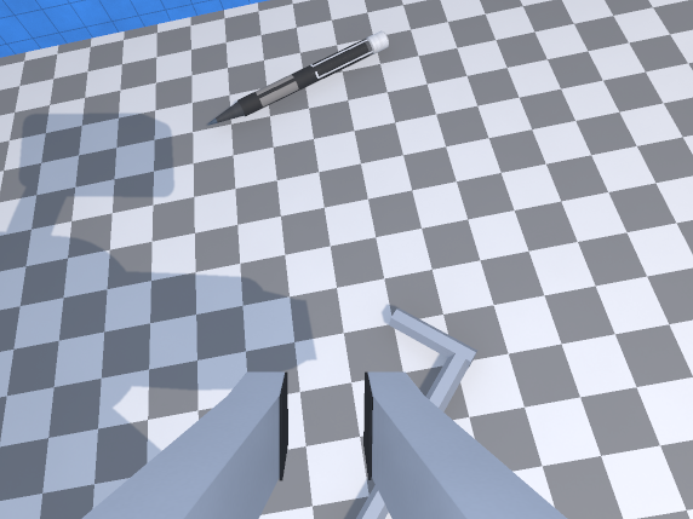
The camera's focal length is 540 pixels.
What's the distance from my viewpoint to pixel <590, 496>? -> 178 mm.
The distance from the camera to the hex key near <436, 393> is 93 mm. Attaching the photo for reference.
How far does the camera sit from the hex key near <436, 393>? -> 93 mm.
